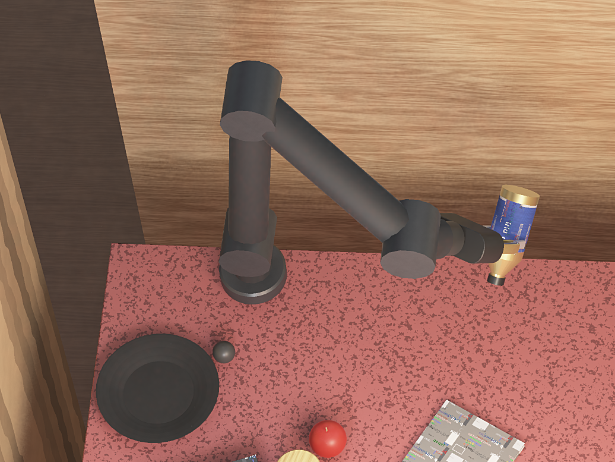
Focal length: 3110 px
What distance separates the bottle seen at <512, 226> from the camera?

5.25 m

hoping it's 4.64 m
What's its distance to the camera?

5.25 m

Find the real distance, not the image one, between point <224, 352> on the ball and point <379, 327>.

0.28 m

